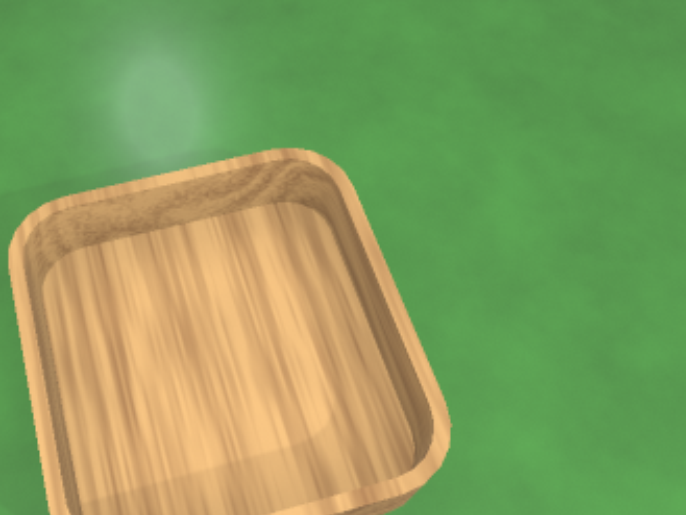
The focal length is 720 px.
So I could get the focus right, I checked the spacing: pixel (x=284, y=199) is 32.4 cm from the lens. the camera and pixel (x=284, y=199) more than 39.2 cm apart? No
